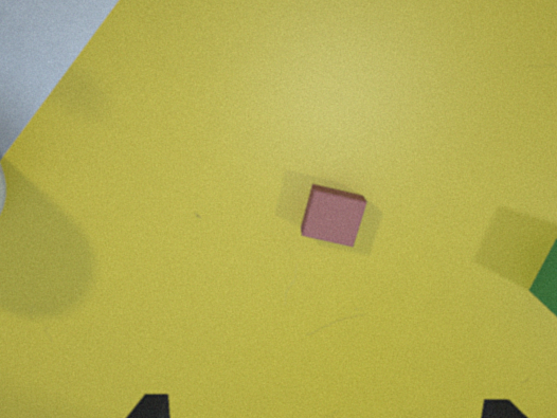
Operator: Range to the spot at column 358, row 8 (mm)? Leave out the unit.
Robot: 184
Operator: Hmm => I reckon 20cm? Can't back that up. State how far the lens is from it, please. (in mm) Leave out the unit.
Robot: 184
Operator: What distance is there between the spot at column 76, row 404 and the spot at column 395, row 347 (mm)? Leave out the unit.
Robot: 157
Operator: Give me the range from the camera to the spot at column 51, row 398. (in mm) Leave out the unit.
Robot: 237
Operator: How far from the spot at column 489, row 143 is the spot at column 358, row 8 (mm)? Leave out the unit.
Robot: 76
